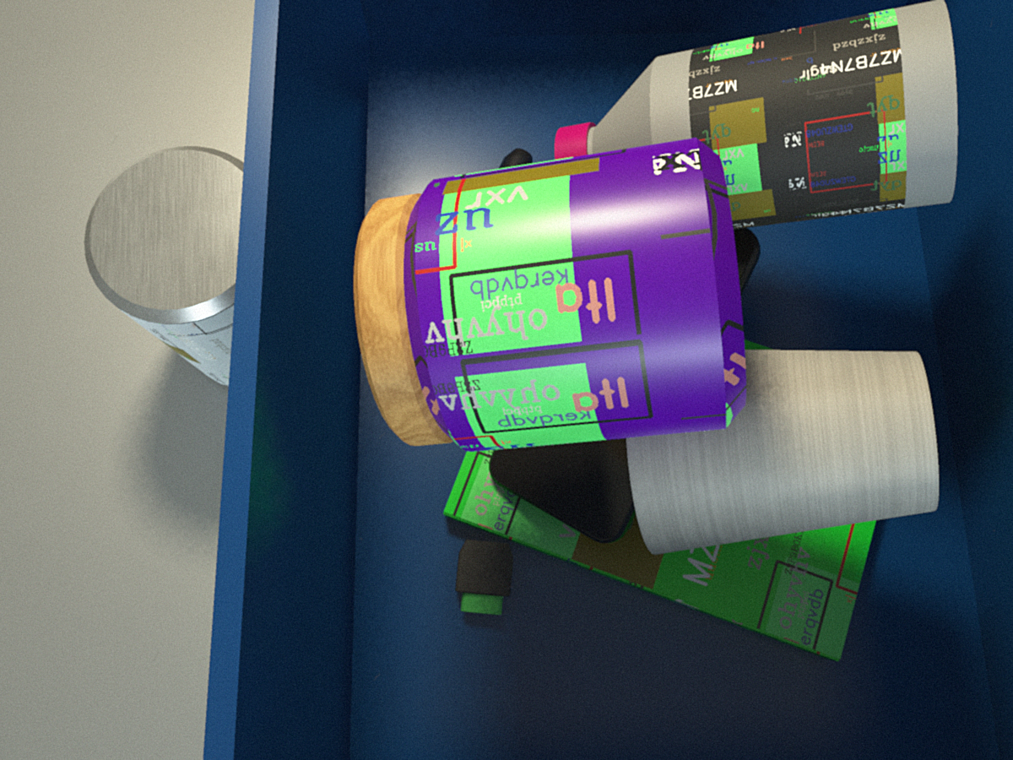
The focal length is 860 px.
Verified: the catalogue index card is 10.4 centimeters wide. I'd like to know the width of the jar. approximately 10.2 centimeters
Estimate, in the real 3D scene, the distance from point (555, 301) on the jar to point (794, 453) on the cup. approximately 10.4 centimeters
